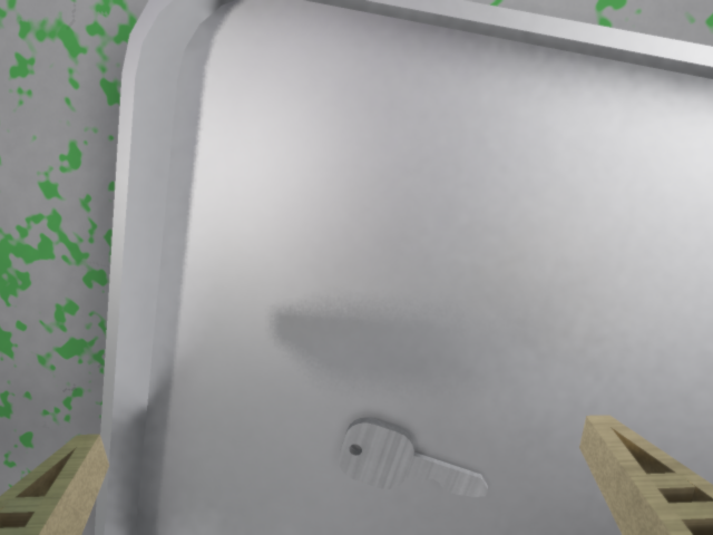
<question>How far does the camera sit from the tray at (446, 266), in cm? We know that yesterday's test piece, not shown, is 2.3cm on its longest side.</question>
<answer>14.6</answer>
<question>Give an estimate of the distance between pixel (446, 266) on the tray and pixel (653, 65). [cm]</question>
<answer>6.5</answer>
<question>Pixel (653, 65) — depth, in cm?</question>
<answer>12.1</answer>
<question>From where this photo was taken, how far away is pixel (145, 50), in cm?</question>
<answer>12.1</answer>
